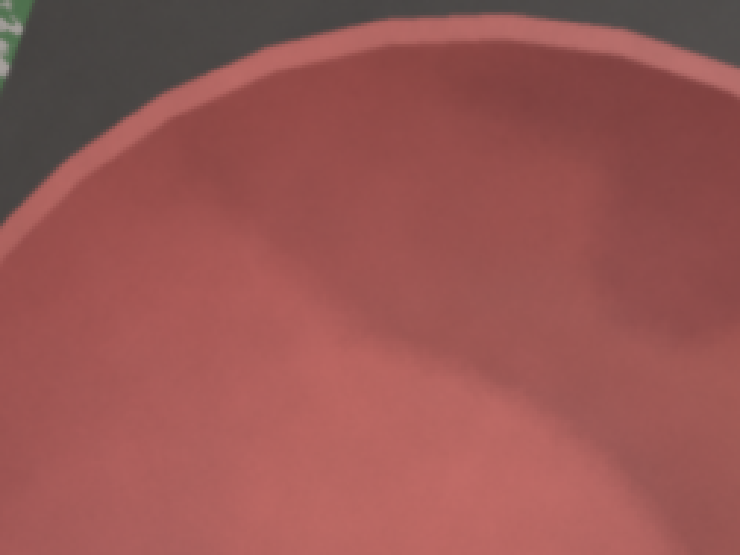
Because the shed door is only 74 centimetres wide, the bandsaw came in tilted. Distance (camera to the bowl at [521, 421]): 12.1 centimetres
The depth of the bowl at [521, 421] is 12.1 centimetres.
